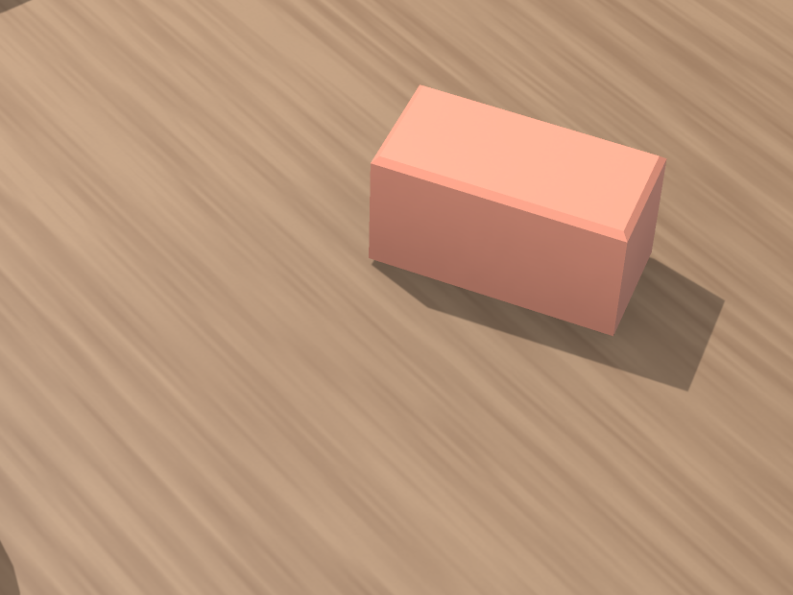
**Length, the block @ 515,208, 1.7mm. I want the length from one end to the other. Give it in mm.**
1.7mm can't be right. It looks like about 63mm.

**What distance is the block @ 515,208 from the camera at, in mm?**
roughly 410mm

